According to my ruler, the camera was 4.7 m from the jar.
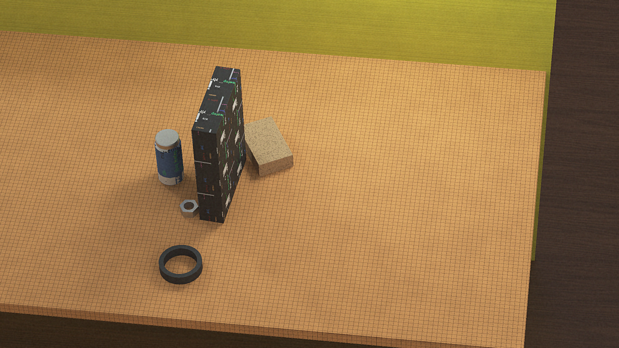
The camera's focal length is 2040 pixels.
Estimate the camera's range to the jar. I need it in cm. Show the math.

Depth ≈ 470.0 cm (given)
So the depth is 470.0 cm.
